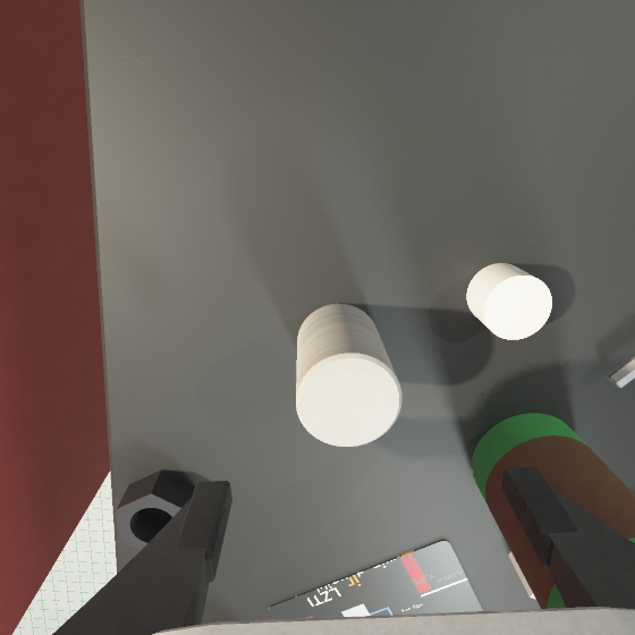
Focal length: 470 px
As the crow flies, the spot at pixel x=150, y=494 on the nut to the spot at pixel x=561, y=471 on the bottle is 5.5 inches.
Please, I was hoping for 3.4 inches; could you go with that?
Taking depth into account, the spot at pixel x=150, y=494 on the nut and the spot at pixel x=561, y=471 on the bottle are 5.5 inches apart.
